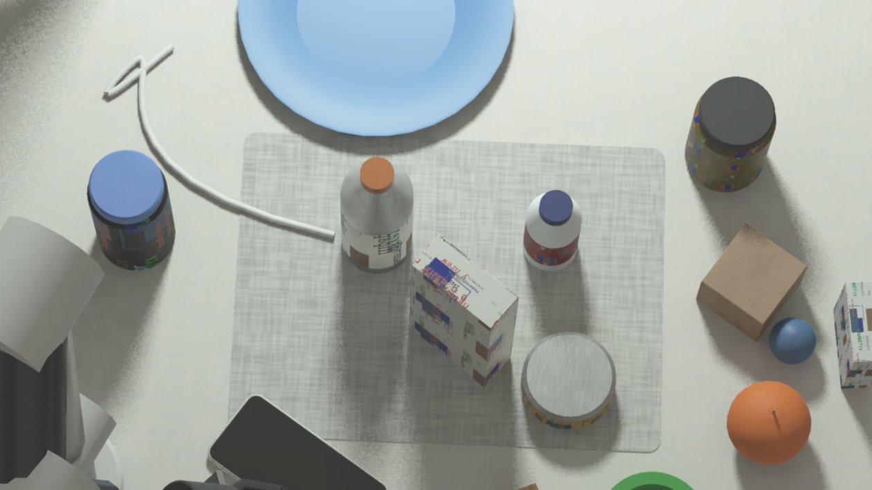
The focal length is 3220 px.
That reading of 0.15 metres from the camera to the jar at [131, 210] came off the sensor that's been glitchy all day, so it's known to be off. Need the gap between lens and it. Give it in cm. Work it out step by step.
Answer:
Real size ≈ 6.9 cm
Edges: (93, 219), (169, 200)
Apparent size = √((169 − 93)² + (219 − 200)²) = 78 px
Depth = focal length × real size / apparent size = 3220 × 6.9 / 78 = 284.8 cm
